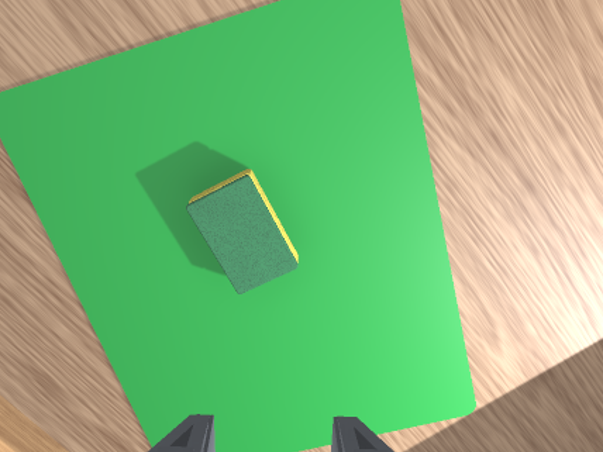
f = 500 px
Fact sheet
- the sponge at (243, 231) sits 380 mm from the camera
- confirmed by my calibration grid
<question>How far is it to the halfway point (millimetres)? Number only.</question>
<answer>190</answer>
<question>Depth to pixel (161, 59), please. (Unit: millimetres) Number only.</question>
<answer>361</answer>
